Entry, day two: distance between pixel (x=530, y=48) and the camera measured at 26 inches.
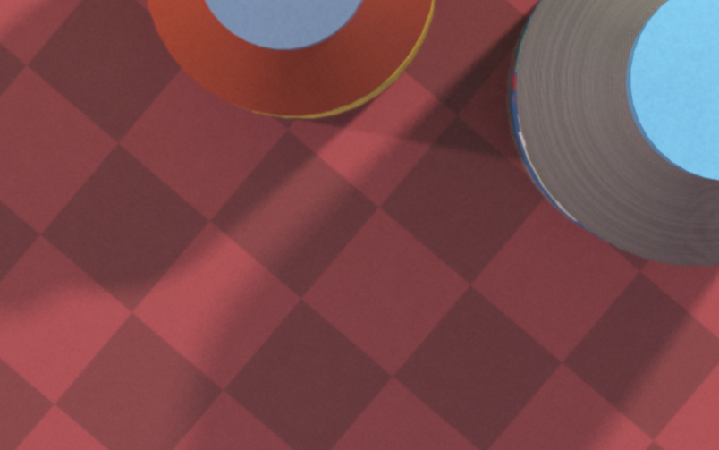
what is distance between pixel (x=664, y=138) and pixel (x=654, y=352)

Straight line: 7.9 inches.

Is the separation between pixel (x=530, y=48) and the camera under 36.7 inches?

Yes

